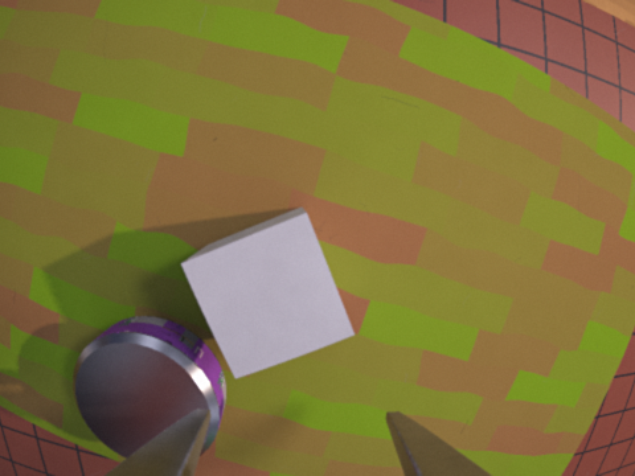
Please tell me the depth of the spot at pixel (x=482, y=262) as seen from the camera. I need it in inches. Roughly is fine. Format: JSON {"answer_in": 8}
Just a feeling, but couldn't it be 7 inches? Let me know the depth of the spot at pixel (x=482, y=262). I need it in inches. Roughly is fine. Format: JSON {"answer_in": 8}
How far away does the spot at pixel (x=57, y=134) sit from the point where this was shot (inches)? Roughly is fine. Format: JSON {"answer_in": 7}
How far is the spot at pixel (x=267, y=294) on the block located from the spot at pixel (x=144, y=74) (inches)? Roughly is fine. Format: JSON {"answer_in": 5}
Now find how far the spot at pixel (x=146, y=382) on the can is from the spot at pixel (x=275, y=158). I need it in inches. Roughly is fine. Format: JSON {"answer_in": 5}
